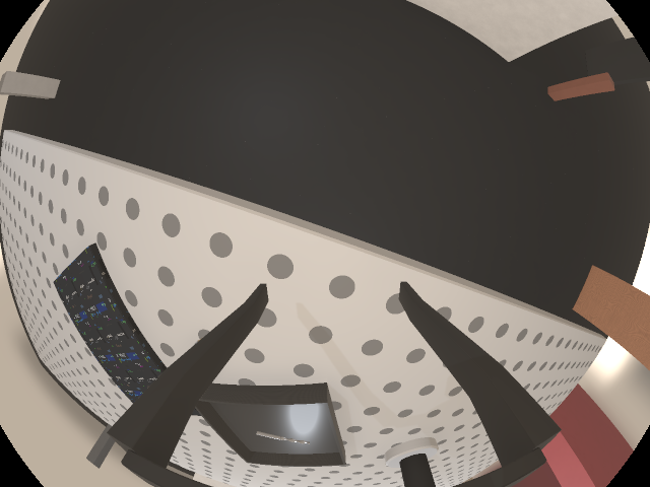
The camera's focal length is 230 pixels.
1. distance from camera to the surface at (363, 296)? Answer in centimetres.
Roughly 17.2 cm
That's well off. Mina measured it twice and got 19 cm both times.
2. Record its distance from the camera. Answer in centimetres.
19 cm
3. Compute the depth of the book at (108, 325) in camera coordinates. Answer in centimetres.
Roughly 19.4 cm
